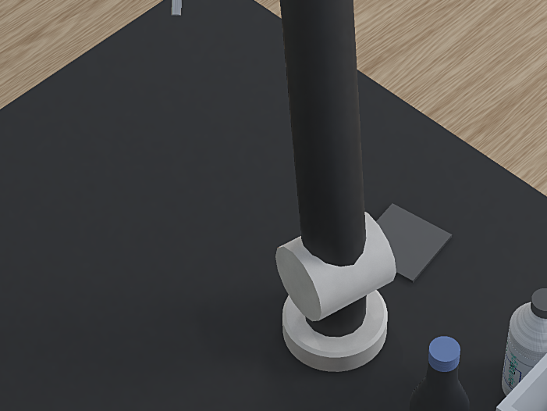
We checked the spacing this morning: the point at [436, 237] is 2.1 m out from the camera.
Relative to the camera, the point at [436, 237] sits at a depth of 2.1 m.
